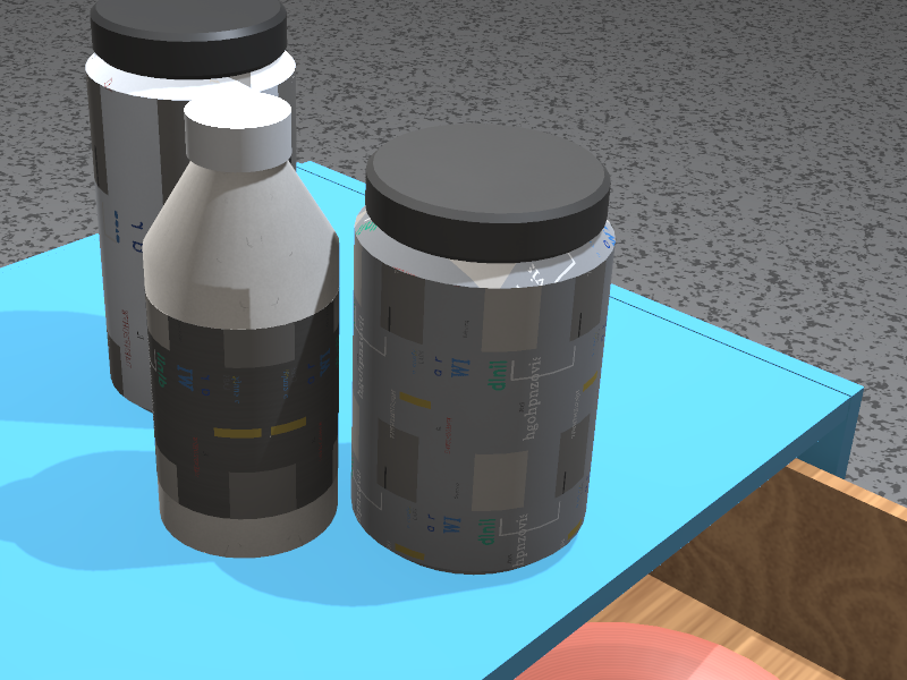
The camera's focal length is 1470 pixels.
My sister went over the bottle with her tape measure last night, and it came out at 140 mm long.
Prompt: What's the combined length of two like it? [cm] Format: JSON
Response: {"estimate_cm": 28}

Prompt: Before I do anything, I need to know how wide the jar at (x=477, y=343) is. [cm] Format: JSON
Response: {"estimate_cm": 7.2}

